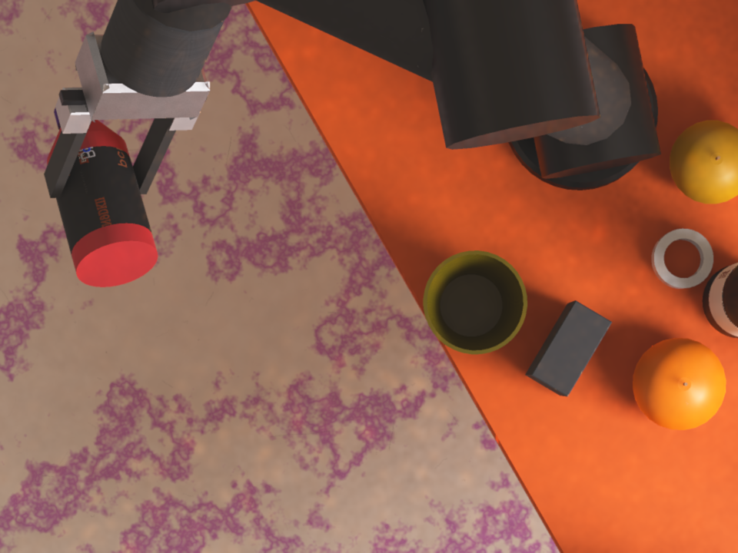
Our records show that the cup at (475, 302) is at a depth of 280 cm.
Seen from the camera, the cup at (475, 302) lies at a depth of 280 cm.
